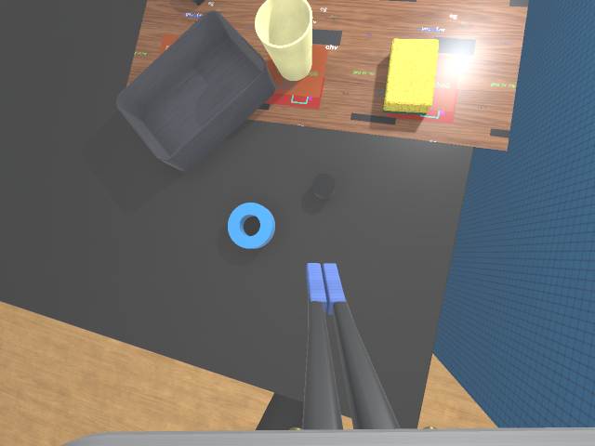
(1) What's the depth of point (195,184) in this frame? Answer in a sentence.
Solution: I'd estimate 0.479 meters.
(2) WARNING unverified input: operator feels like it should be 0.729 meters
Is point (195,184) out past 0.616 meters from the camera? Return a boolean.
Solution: false
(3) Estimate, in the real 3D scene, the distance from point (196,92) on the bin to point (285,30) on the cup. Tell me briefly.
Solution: About 0.172 meters.
